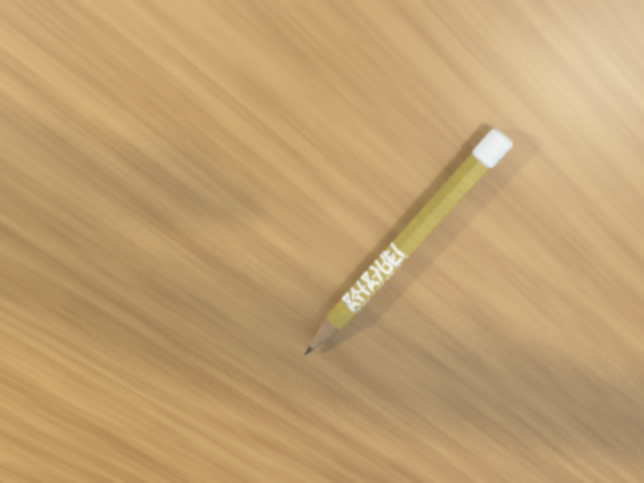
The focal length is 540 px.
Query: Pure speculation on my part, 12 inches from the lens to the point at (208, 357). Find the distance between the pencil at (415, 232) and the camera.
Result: 8.7 inches.
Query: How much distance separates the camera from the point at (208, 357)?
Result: 10.2 inches.
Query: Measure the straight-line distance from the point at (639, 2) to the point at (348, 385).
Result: 8 inches.
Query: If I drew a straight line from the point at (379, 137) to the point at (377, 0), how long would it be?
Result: 1.9 inches.
